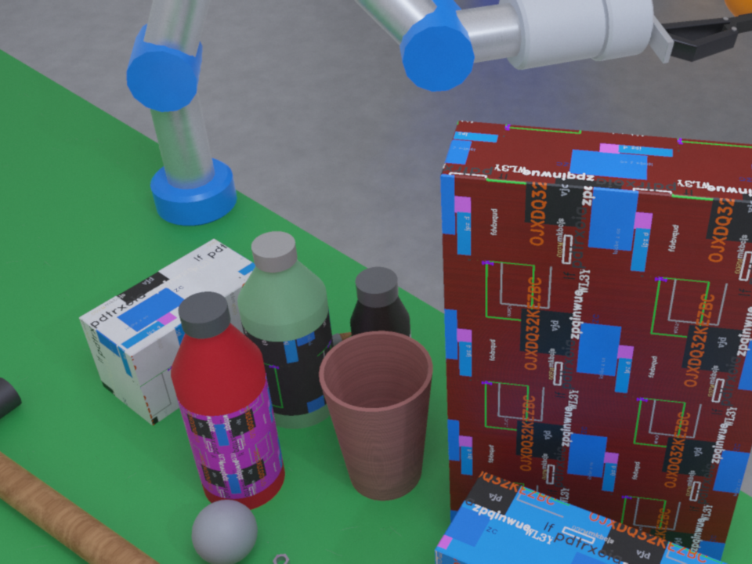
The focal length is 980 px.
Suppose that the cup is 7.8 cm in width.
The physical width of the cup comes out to 7.8 cm.
